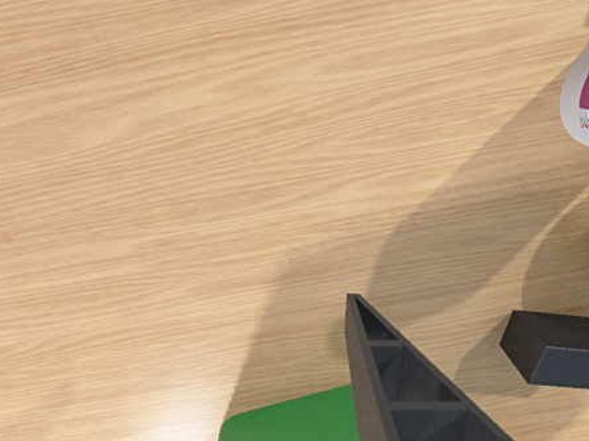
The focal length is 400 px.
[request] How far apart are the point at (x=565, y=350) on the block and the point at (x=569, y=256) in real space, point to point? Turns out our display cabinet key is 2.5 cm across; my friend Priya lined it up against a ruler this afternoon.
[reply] Roughly 5.9 cm.
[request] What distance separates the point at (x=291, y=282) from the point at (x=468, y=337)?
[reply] Roughly 12.9 cm.
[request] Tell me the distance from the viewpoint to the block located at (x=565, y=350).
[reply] Roughly 23.2 cm.
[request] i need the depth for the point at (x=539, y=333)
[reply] Roughly 24.3 cm.
